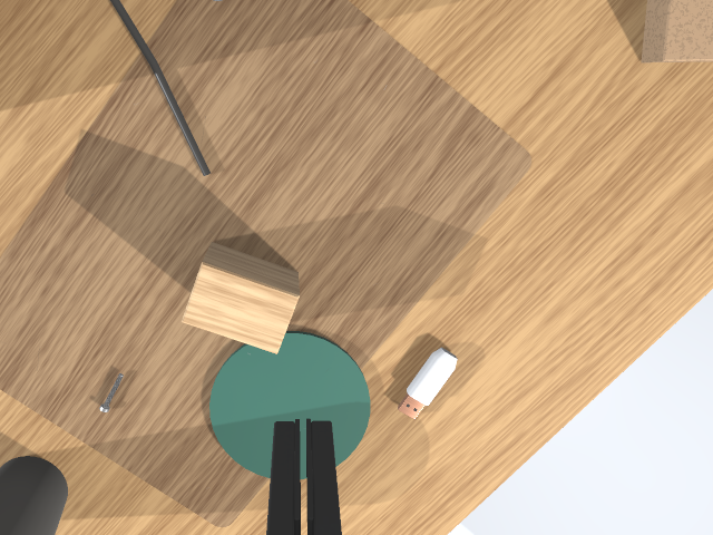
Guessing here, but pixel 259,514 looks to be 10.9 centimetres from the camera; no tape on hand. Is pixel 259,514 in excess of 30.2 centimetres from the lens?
Yes.
